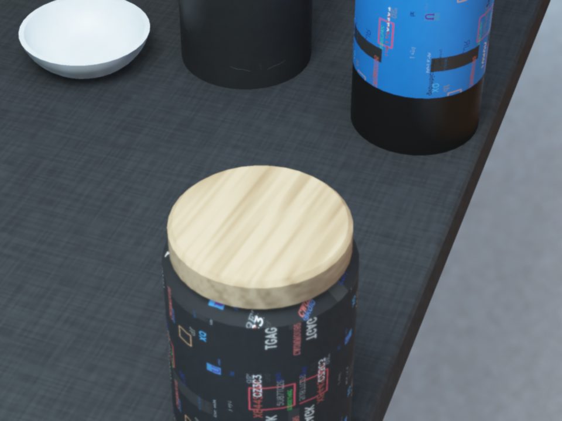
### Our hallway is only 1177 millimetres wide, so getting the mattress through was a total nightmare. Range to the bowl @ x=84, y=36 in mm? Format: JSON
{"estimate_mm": 832}

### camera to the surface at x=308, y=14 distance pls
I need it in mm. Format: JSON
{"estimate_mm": 792}

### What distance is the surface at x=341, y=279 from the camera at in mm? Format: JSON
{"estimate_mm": 514}

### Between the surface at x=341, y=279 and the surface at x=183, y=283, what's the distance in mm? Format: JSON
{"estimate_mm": 62}

